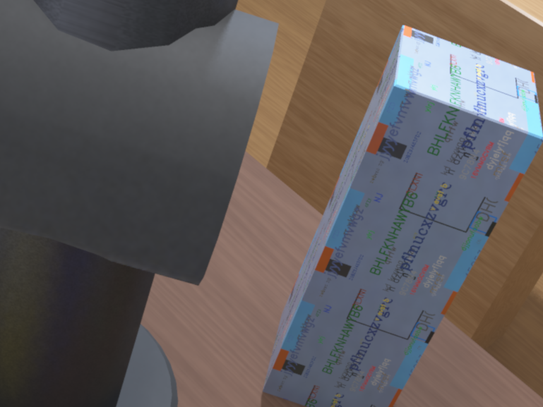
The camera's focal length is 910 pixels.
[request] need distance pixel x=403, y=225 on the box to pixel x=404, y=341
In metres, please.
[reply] 0.074
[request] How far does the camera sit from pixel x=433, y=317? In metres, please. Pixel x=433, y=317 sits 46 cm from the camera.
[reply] 0.46
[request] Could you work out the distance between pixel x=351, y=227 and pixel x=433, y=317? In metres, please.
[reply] 0.068
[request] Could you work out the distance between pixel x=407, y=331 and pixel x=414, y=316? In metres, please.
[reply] 0.011
